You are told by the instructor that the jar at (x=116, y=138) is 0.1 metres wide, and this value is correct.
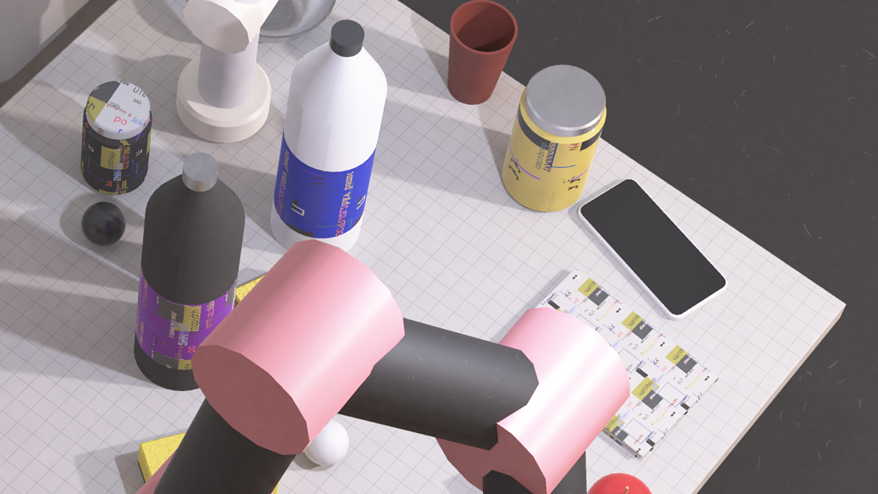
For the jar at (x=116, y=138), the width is 0.1 metres.
